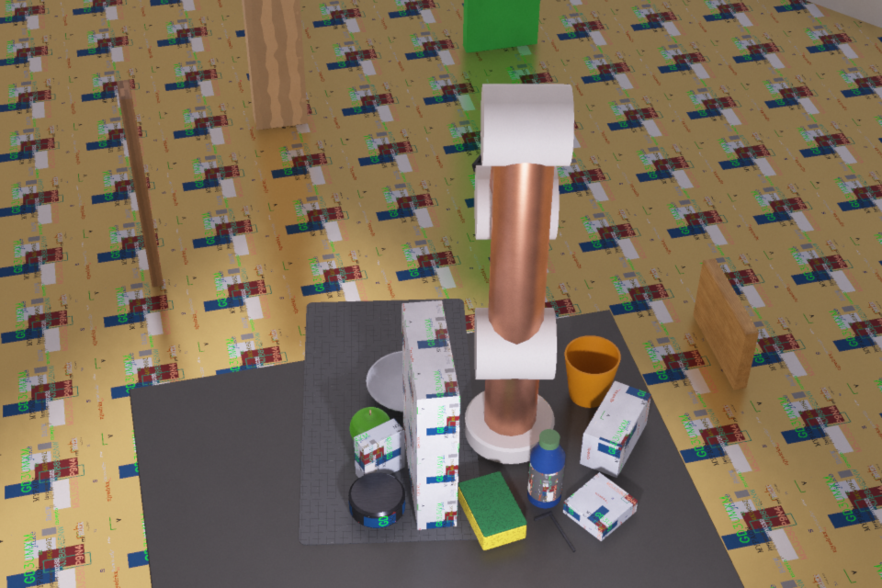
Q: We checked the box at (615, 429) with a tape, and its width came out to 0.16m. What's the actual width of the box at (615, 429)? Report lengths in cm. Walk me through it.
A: Real size = 16.0 cm (given)
So the width is 16.0 cm.
